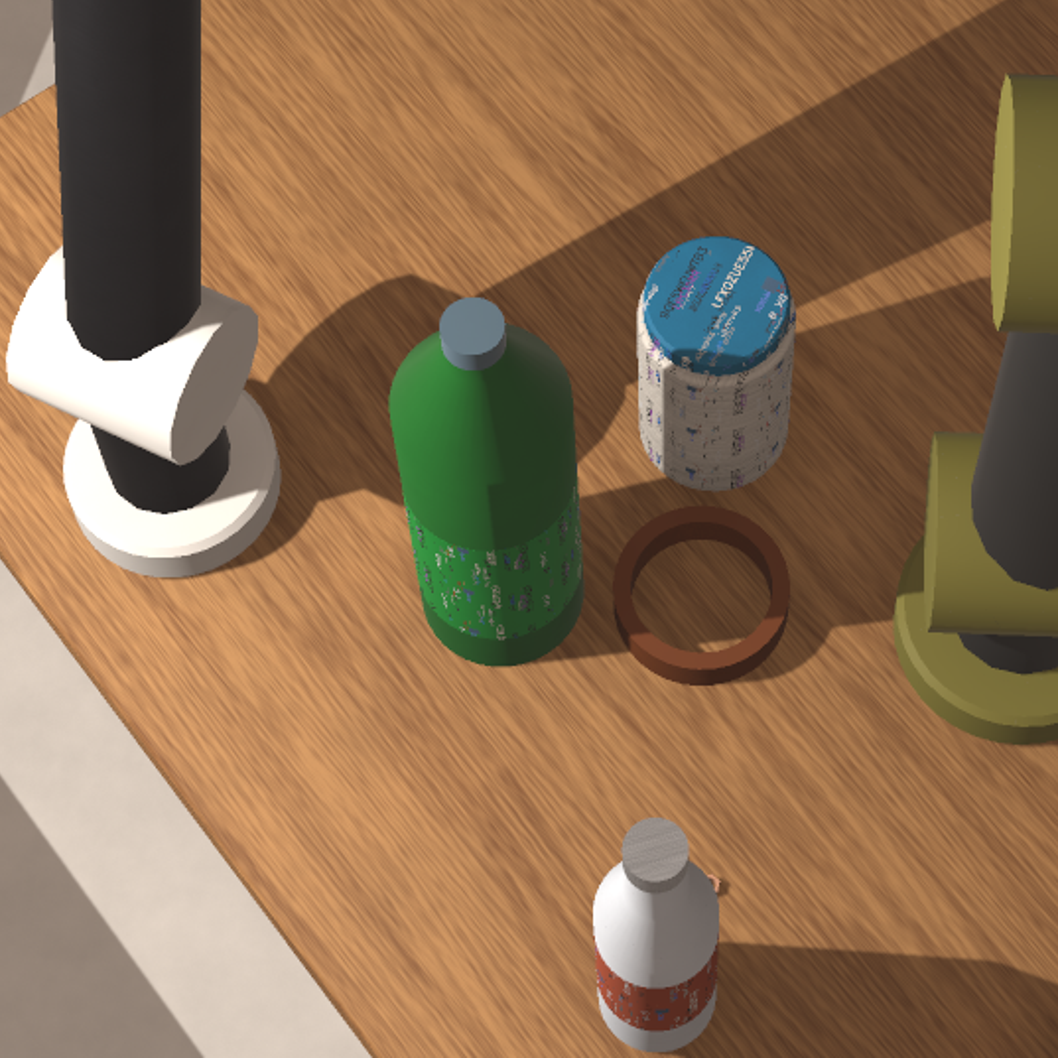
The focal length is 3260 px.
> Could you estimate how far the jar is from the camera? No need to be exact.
Roughly 1.7 m.
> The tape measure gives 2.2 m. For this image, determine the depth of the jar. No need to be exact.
2.2 m.
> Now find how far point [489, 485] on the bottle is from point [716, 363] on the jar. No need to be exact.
Roughly 0.2 m.
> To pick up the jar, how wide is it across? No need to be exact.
Roughly 0.1 m.
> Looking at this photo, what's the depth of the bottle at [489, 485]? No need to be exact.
Roughly 2 m.
